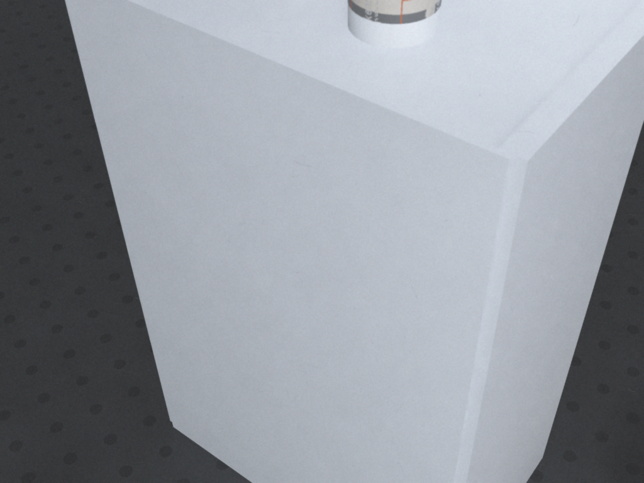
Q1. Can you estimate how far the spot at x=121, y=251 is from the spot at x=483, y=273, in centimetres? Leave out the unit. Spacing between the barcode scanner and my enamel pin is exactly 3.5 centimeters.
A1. 72.1

